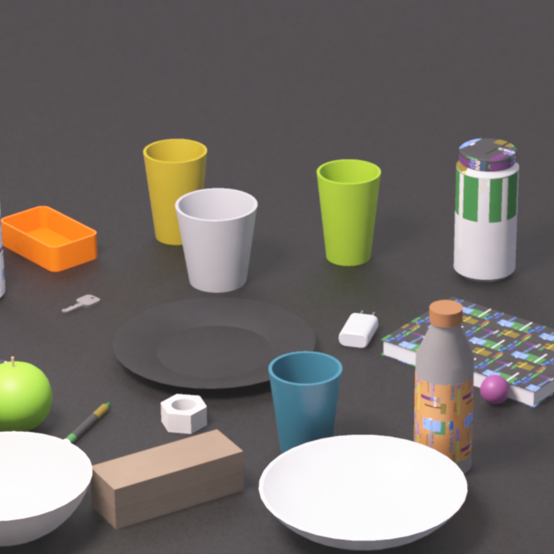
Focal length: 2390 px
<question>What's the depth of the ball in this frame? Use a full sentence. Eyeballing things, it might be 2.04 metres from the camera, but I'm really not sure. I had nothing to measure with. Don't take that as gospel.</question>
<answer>The z-distance from the camera to the ball is 2.31 metres.</answer>
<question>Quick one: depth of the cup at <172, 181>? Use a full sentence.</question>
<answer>The z-distance from the camera to the cup at <172, 181> is 2.62 metres.</answer>
